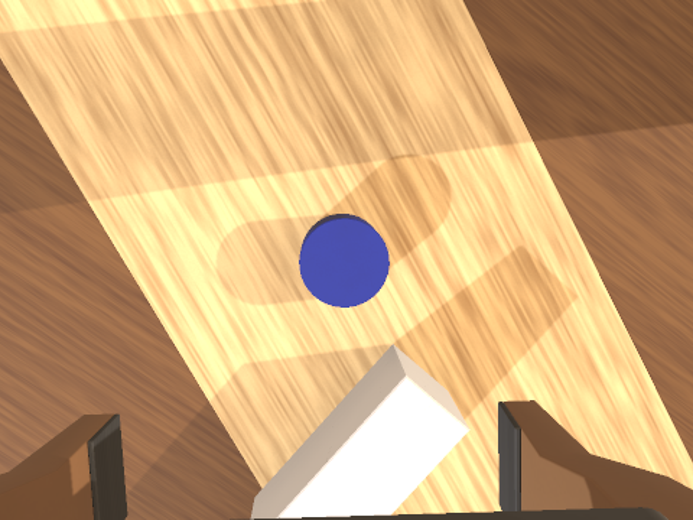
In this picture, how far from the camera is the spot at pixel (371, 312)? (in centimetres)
37.5
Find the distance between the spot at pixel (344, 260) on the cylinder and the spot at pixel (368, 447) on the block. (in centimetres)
9
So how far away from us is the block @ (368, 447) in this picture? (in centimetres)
32.4
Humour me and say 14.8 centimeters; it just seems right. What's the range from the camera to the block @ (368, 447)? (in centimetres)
32.4
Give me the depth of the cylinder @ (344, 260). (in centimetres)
33.8
